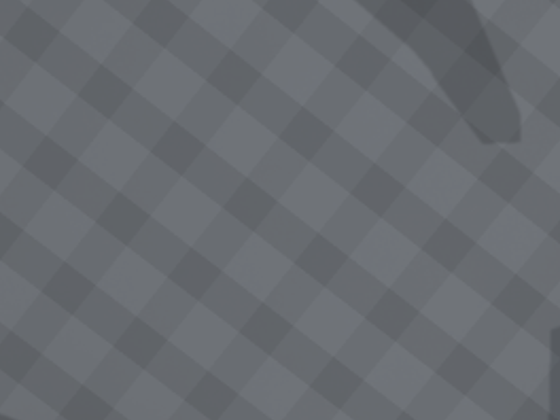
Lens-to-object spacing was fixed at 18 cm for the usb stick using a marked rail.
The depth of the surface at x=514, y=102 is 19.5 cm.
